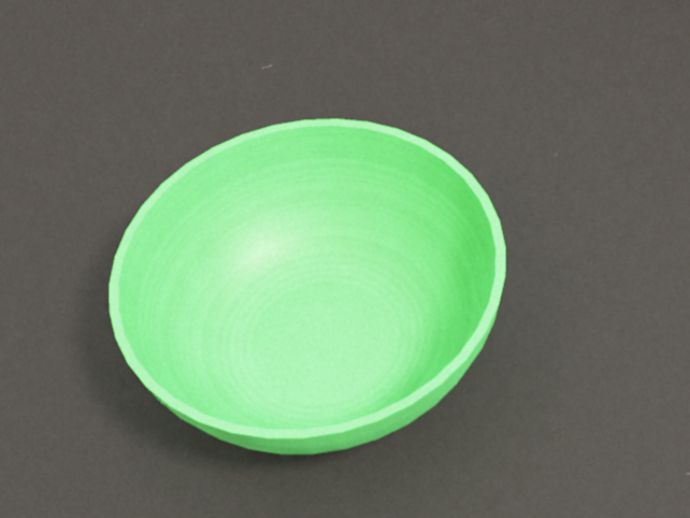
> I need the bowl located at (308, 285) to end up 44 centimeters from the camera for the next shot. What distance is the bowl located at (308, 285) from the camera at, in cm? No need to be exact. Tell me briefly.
53 centimeters from the camera.
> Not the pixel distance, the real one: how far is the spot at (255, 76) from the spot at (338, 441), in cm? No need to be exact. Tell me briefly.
It's about 21 centimeters.
